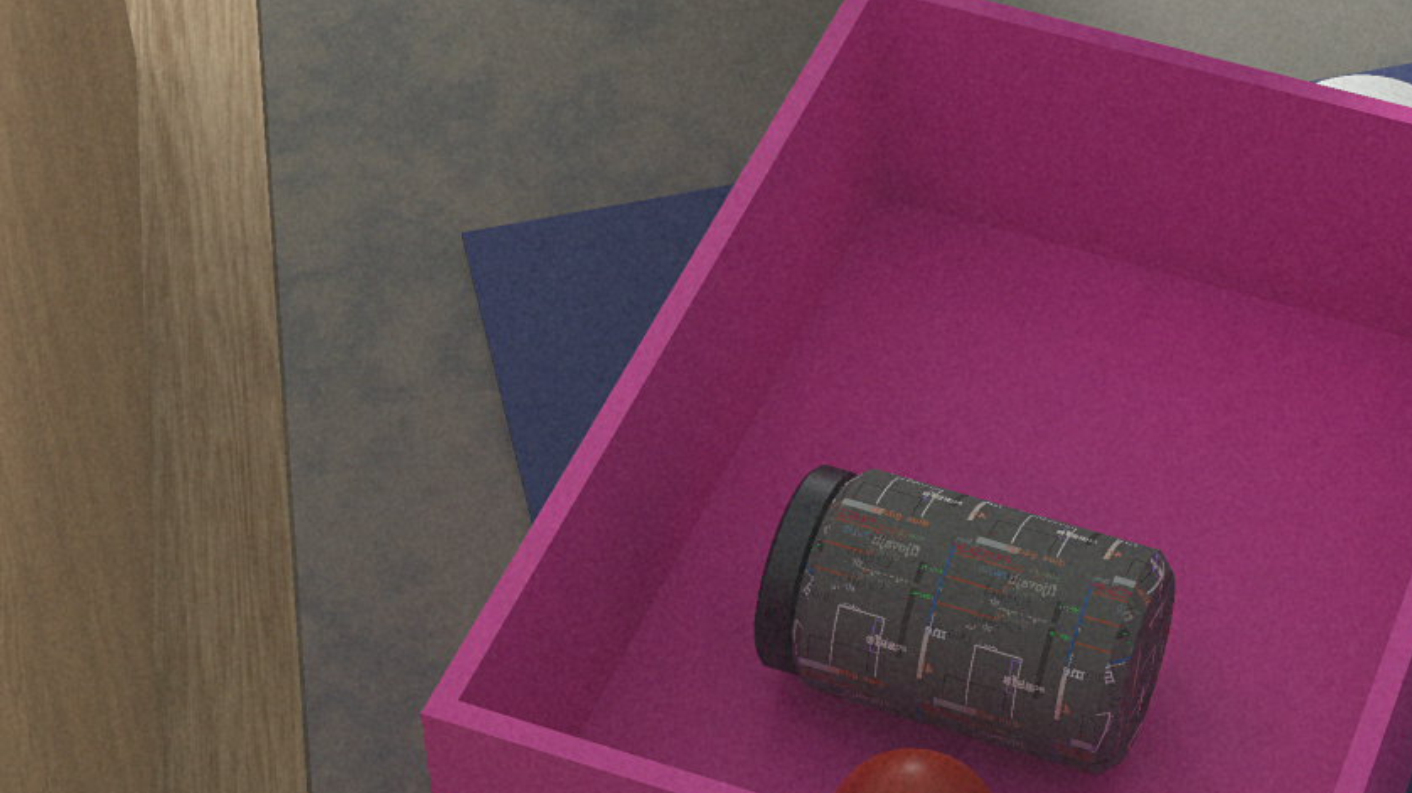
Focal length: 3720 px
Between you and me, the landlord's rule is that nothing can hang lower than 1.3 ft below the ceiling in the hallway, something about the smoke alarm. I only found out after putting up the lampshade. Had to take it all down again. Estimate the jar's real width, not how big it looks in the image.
0.3 ft

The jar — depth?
4.3 ft

